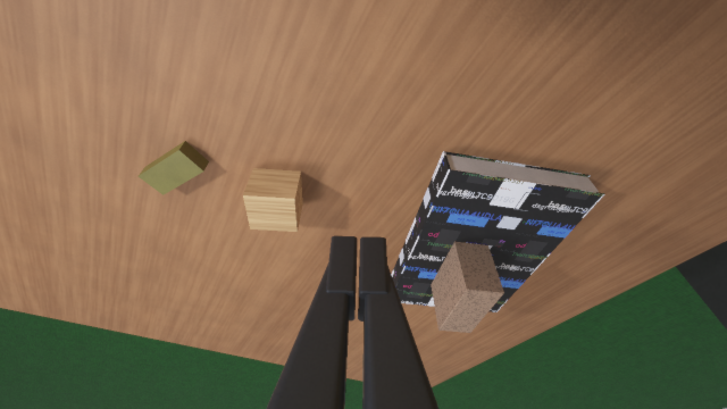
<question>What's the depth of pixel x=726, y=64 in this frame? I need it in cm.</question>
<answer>23.5 cm</answer>
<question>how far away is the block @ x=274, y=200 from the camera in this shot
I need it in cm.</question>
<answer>27.5 cm</answer>
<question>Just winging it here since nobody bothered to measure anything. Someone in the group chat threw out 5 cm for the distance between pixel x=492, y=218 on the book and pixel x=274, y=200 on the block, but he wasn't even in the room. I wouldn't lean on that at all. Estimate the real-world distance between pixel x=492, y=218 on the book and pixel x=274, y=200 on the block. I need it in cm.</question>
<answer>19.2 cm</answer>
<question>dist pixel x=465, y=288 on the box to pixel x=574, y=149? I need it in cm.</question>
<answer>14.9 cm</answer>
